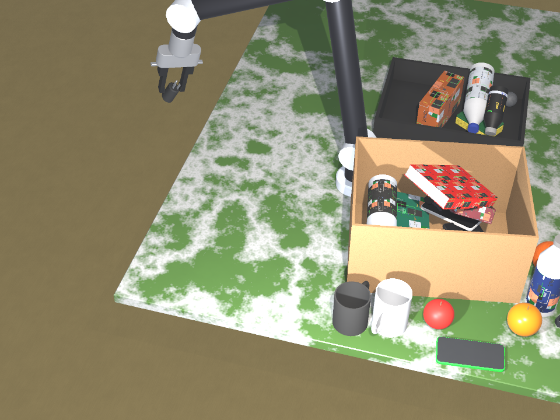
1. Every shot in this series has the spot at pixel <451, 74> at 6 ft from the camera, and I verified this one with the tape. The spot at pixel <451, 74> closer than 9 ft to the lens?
Yes.
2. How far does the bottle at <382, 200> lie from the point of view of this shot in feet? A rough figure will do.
5 ft.
